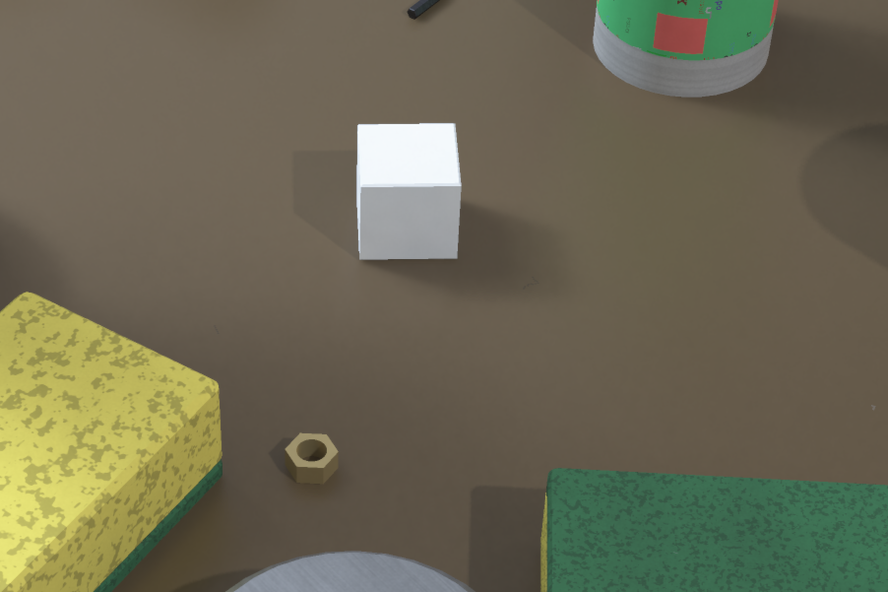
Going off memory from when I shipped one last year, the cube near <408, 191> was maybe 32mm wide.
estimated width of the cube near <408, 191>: 31mm
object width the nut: 14mm
